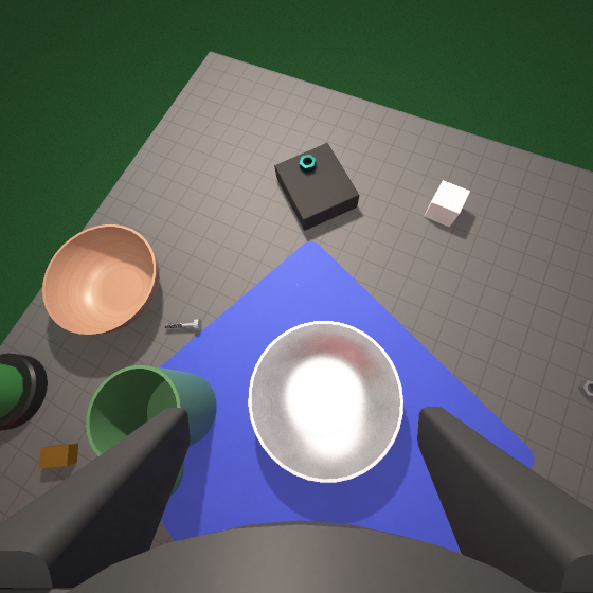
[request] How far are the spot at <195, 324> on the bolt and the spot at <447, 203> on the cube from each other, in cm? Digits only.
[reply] 34.2
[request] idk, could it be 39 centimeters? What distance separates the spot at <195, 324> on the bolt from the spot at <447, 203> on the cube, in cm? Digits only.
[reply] 34.2
